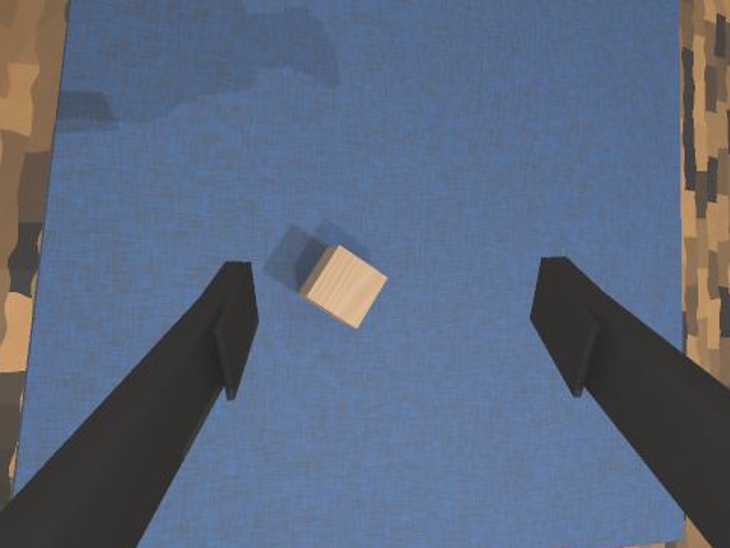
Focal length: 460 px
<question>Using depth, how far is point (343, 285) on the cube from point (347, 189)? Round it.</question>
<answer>Around 0.09 meters</answer>
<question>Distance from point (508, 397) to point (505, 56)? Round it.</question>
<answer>Around 0.31 meters</answer>
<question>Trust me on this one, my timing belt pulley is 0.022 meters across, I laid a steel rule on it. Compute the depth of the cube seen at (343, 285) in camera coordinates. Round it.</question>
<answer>Around 0.33 meters</answer>
